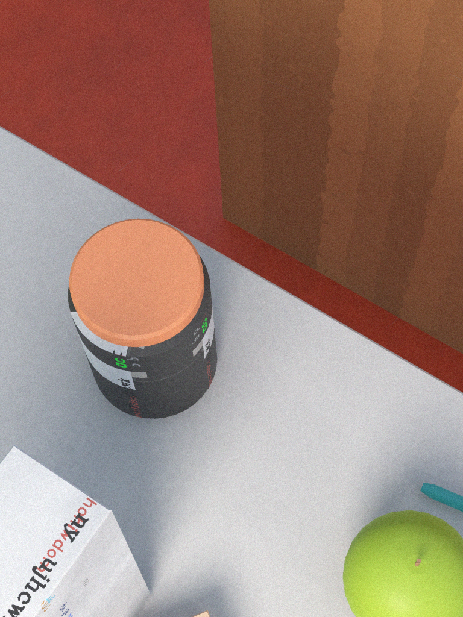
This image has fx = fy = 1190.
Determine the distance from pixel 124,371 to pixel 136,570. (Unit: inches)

about 4.8 inches

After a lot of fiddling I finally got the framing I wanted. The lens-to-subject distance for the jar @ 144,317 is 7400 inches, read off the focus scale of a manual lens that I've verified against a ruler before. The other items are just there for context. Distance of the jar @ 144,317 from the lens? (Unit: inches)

7400 inches can't be right. It looks like about 27.2 inches.

